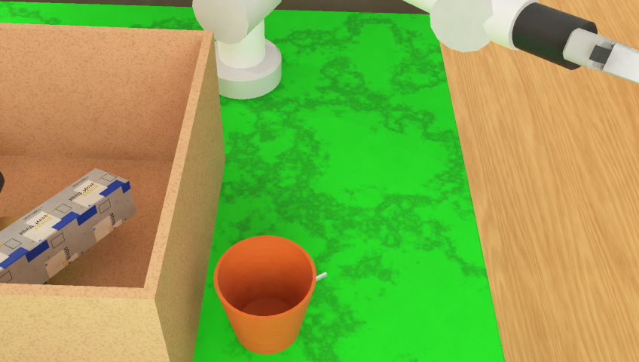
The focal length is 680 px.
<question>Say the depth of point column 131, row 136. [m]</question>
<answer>about 0.73 m</answer>
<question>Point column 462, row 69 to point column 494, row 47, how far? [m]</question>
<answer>about 0.175 m</answer>
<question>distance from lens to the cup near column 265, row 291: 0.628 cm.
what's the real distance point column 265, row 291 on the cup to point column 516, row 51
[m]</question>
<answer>about 1.817 m</answer>
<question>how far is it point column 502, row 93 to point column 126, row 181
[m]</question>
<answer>about 1.632 m</answer>
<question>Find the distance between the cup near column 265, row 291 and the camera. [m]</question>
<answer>About 0.628 m, going by the photo. Is 0.628 cm a typo?</answer>
